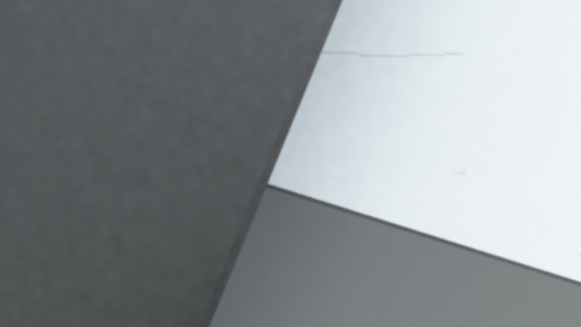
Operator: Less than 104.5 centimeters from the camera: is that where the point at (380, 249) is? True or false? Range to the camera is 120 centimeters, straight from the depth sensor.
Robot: false
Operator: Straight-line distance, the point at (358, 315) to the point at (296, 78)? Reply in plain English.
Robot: Between the point at (358, 315) and the point at (296, 78), the distance is 19.5 centimeters.
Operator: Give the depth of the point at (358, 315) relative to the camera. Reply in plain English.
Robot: The z-distance from the camera to the point at (358, 315) is 119.1 centimeters.
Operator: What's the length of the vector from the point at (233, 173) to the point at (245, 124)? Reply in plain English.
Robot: Straight-line distance, the point at (233, 173) to the point at (245, 124): 1 centimeter.
